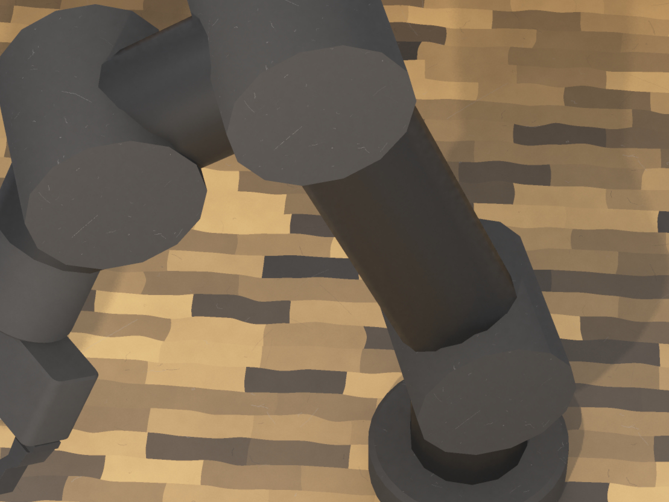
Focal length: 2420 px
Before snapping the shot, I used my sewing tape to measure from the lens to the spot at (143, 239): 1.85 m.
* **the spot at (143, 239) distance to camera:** 1.85 m
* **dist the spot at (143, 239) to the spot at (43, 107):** 0.13 m
